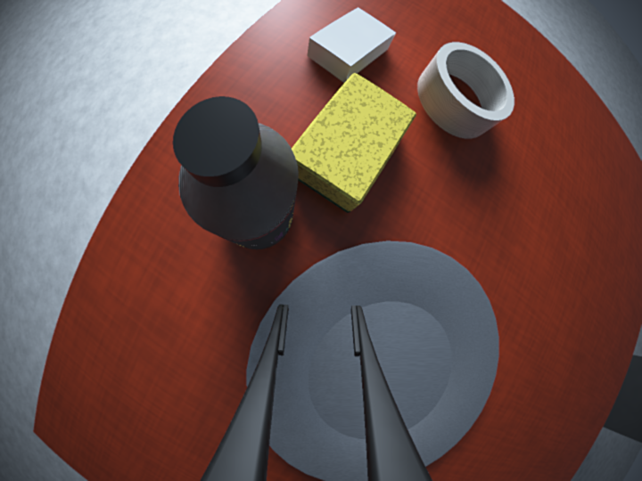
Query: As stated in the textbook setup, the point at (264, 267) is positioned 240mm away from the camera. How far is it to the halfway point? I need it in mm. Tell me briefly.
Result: That comes to 120mm.
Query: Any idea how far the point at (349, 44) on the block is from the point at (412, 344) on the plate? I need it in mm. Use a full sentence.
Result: A straight line from the point at (349, 44) on the block to the point at (412, 344) on the plate would be 293mm long.
